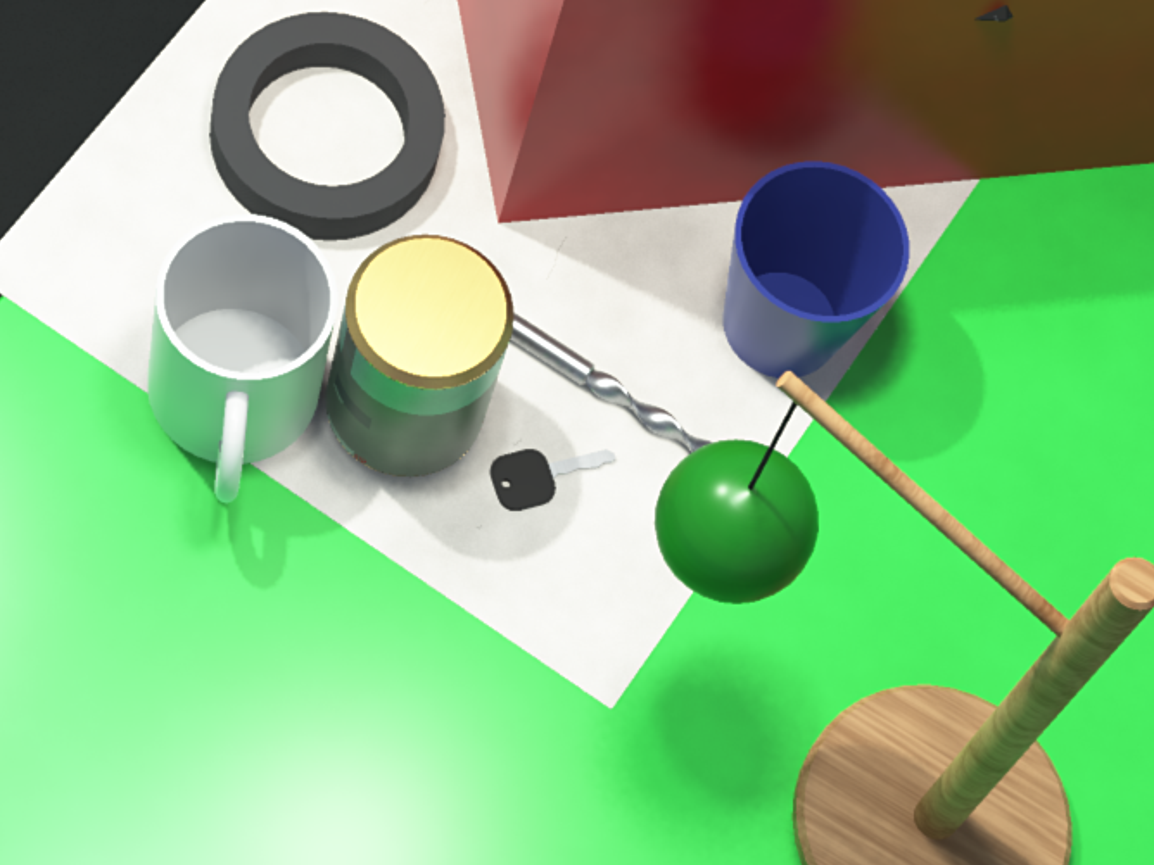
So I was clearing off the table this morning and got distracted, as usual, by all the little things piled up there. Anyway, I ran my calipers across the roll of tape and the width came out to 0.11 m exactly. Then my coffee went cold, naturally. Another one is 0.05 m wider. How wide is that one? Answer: 0.16 m
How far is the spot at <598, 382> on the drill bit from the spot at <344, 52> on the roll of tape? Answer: 0.2 m
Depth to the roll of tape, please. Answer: 1.67 m
